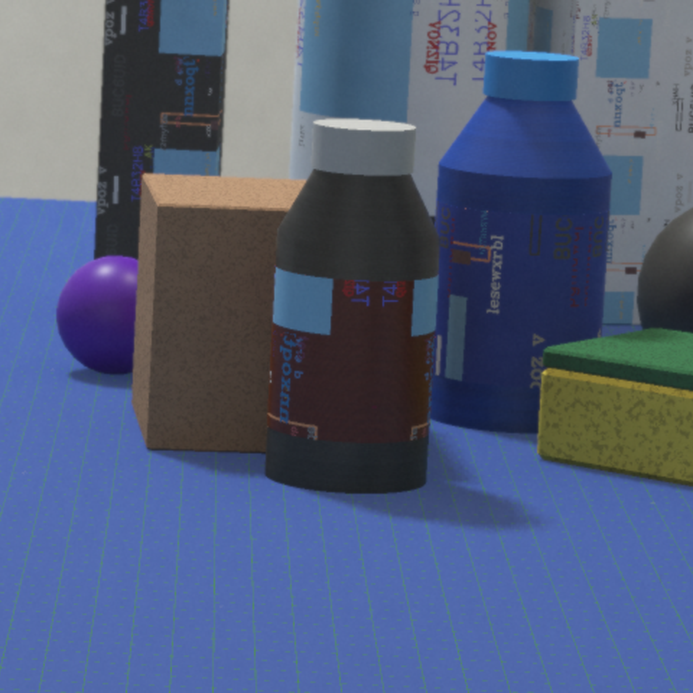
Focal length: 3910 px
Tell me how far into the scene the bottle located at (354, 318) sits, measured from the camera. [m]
1.122 m.
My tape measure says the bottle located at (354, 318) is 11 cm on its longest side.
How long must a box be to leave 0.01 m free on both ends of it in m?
0.13 m.
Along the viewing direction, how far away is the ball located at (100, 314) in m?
1.316 m.
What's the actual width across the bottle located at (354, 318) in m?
0.048 m.
